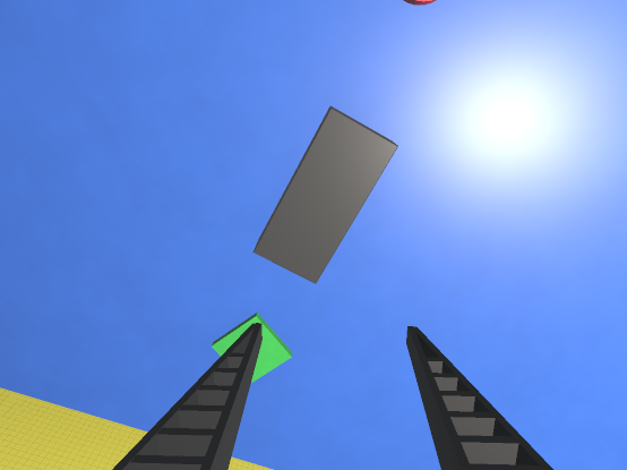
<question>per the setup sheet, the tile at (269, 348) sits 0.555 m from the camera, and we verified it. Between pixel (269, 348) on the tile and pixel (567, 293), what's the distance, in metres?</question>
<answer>0.374</answer>
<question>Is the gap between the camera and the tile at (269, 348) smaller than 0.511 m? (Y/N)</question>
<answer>N.</answer>
